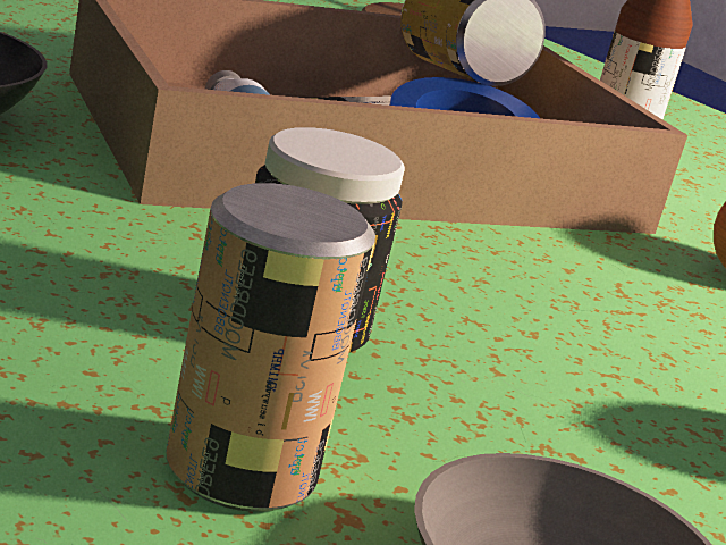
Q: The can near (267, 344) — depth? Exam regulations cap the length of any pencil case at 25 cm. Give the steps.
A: Actual span ≈ 6.4 cm
Opposite edges: (189, 332), (345, 363)
Apparent span = sqrt((345 - 189)^2 + (363 - 332)^2) = 159 px
Focal length ≈ 1340 px
Depth = focal length * actual span / apparent span = 1340 * 6.4 / 159 = 53.9 cm
